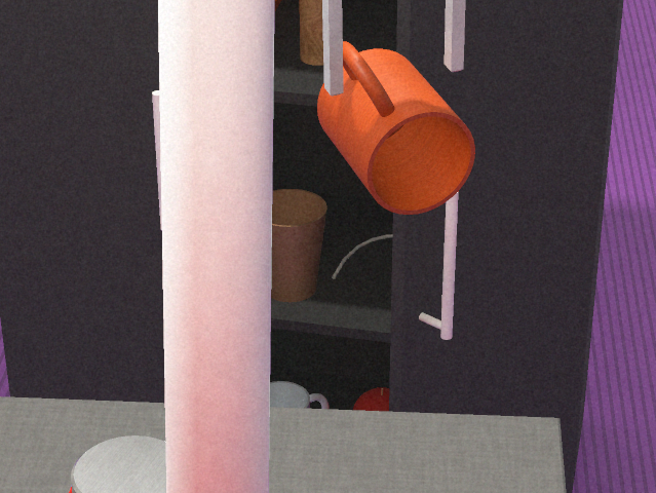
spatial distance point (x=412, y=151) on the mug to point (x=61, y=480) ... 39.8 centimetres
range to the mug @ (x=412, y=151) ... 103.7 centimetres
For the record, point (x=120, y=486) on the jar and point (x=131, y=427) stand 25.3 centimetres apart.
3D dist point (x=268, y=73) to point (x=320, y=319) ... 137.7 centimetres
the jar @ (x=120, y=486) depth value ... 103.4 centimetres
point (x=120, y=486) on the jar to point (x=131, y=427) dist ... 25.3 centimetres
